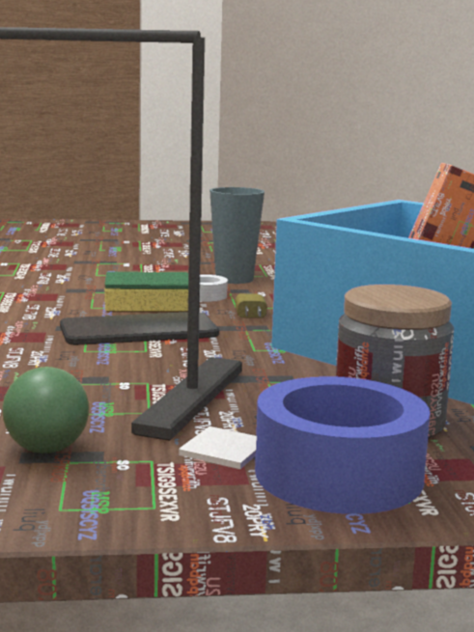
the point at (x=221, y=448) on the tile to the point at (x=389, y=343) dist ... 0.133 m
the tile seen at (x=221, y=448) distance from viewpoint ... 0.635 m
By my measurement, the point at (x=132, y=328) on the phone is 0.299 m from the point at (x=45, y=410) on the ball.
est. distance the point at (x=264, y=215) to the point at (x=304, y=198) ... 0.243 m
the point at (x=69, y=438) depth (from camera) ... 0.615 m
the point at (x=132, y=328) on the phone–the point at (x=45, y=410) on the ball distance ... 0.299 m
